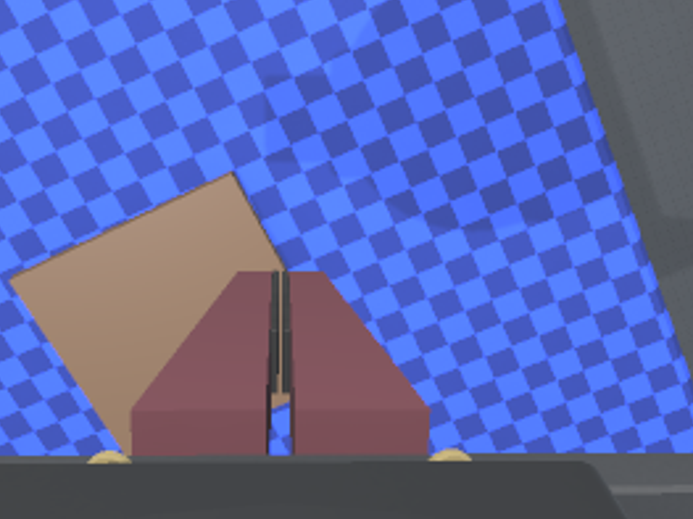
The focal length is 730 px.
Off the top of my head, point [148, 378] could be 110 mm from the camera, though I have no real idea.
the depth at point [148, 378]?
231 mm.
